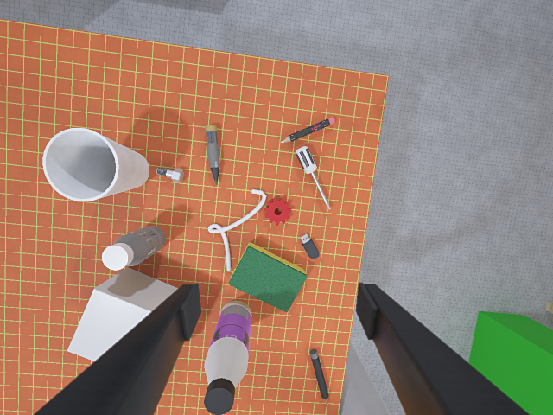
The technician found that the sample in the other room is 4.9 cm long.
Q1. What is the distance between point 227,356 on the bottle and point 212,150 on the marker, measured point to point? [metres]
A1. 0.272

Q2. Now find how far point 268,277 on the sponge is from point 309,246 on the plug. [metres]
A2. 0.082

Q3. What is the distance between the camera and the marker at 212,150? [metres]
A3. 0.374

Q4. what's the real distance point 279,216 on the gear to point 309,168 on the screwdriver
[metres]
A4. 0.088

